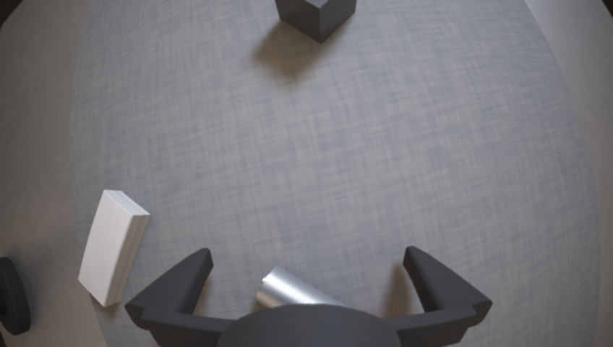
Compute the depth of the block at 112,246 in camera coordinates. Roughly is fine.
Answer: The block at 112,246 has a depth from the camera of 13 cm.
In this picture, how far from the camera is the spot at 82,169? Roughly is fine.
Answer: The spot at 82,169 sits 16 cm from the camera.
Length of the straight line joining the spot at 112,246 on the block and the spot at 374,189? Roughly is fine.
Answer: A string stretched from the spot at 112,246 on the block to the spot at 374,189 would measure 15 cm.
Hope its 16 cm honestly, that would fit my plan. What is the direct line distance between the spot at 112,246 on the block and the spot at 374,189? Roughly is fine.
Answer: From the spot at 112,246 on the block to the spot at 374,189 it is 15 cm.
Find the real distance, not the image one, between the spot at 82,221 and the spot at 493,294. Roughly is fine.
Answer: As the crow flies, the spot at 82,221 to the spot at 493,294 is 28 cm.
